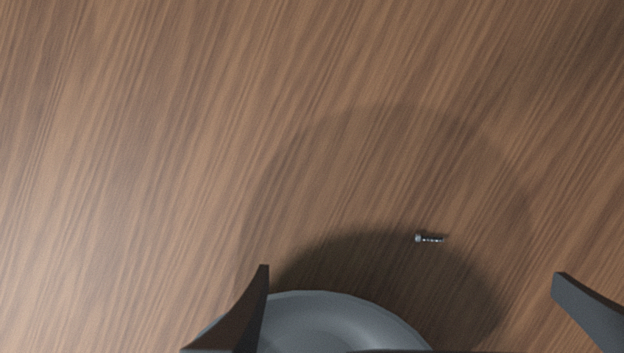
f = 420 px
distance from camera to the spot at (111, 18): 237mm
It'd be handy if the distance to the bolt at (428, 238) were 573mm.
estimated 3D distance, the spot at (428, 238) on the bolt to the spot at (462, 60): 106mm
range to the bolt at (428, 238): 258mm
